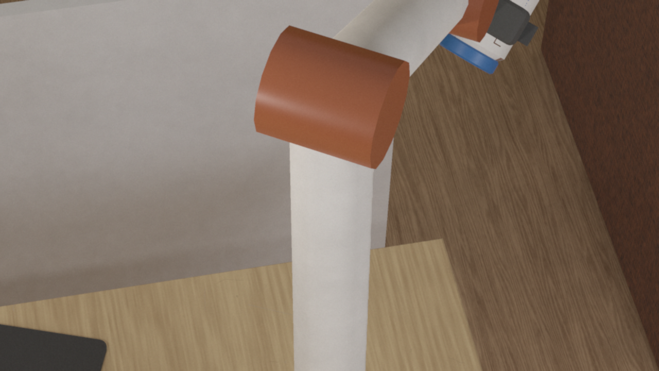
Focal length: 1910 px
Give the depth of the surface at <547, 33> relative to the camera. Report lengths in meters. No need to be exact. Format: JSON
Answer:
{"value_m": 3.3}
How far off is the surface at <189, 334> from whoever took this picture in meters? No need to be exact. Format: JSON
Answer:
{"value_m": 2.1}
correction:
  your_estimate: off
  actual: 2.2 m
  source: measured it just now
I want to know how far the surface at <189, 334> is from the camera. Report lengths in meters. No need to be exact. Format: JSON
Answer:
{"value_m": 2.2}
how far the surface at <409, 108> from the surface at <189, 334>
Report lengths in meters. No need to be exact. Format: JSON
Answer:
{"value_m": 1.2}
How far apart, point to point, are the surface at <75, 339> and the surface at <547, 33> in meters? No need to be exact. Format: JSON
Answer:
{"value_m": 1.5}
